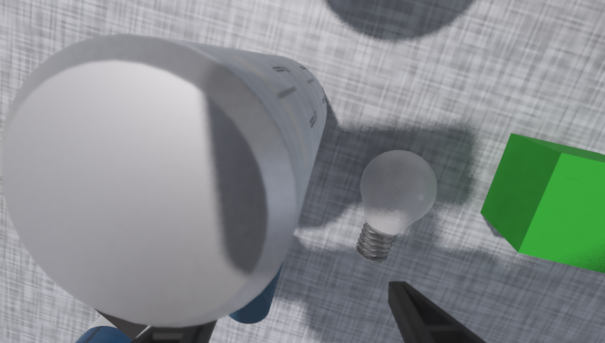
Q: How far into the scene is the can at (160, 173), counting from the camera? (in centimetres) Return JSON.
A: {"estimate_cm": 5.7}
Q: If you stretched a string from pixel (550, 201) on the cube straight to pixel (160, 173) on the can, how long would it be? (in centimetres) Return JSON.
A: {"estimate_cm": 14.7}
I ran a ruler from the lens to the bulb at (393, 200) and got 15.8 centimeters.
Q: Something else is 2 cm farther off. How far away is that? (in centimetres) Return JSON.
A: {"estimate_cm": 17.8}
